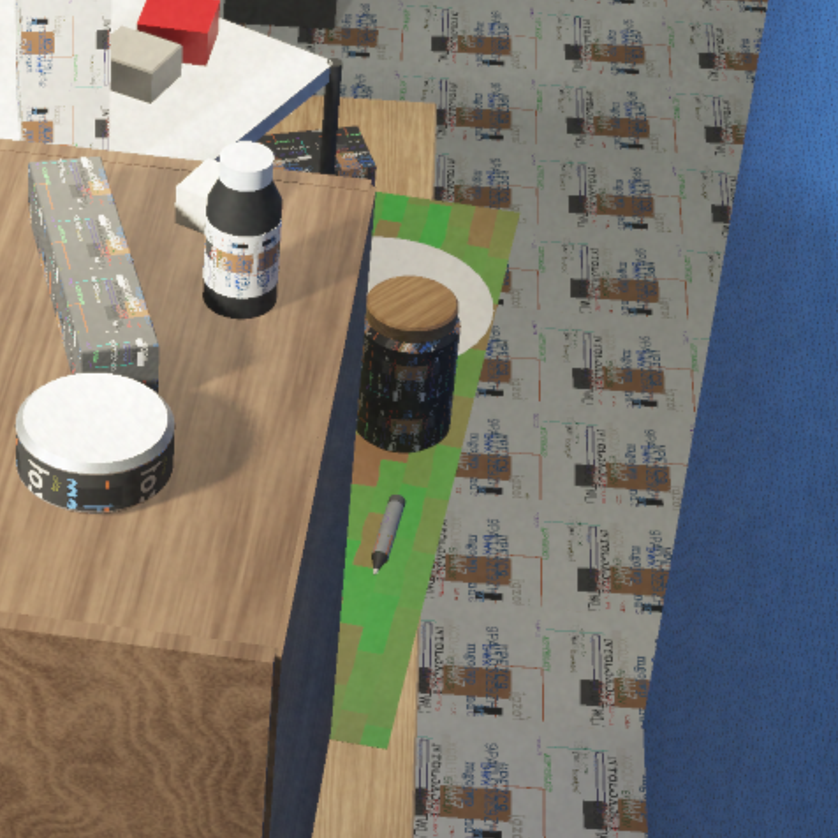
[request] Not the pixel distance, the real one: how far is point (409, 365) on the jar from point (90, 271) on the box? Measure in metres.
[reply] 0.66 meters
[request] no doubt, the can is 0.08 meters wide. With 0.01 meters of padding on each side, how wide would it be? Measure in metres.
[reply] 0.1 meters
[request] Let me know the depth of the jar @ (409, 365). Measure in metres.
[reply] 2.3 meters
